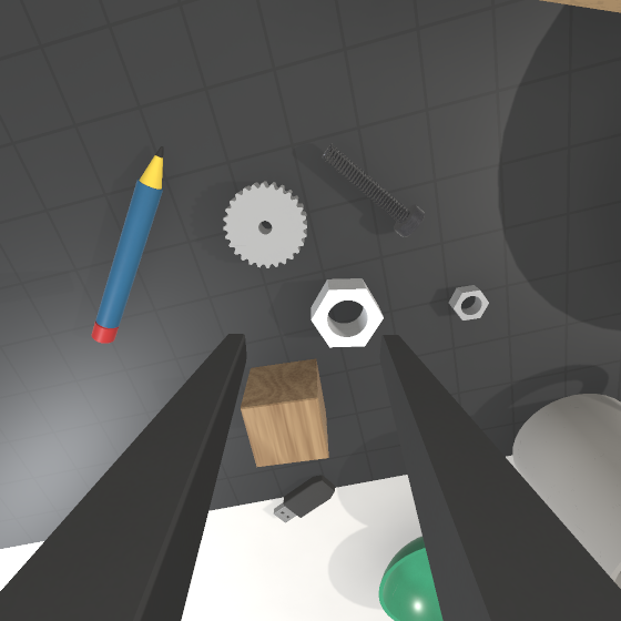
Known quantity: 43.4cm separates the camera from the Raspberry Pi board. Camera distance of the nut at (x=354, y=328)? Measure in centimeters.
approx. 20.9cm

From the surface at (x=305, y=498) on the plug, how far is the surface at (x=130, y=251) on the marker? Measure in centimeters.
approx. 18.9cm

